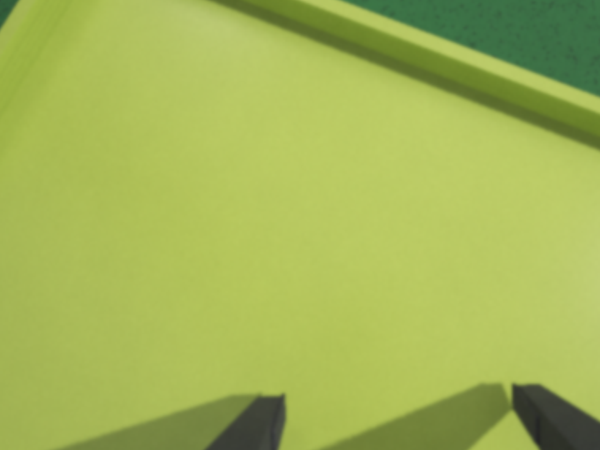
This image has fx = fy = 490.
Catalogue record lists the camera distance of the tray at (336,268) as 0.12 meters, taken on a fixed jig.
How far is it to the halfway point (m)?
0.06 m.

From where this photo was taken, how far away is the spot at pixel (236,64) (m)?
0.134 m.

